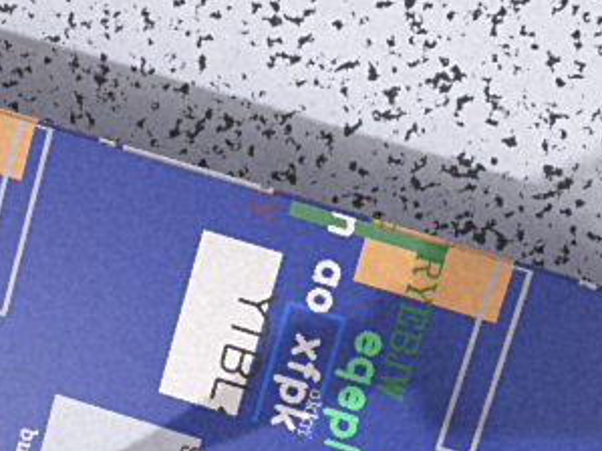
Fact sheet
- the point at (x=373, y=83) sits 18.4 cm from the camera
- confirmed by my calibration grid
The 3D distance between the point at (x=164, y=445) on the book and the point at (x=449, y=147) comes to 9.2 cm.
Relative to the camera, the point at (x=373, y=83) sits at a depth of 18.4 cm.
